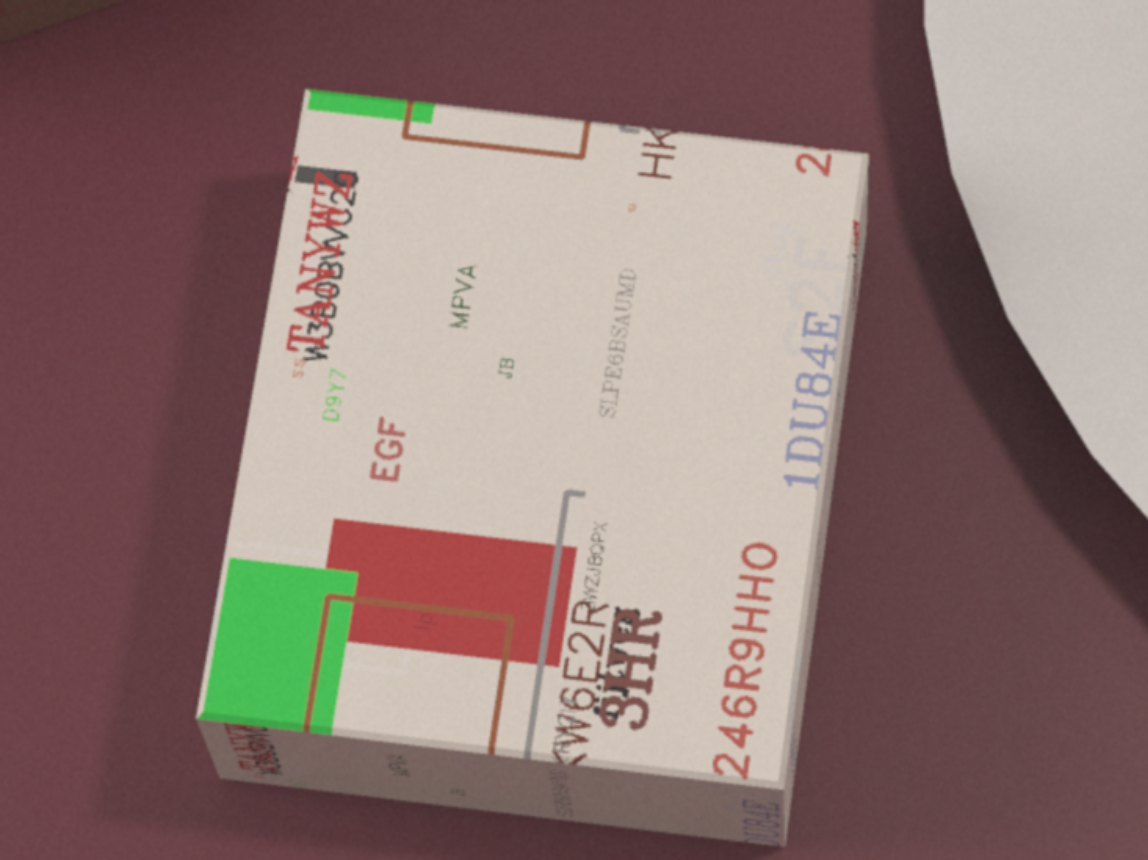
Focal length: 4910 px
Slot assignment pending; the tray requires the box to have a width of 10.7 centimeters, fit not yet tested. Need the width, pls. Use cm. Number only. 7.7
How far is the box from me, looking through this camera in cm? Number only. 63.9
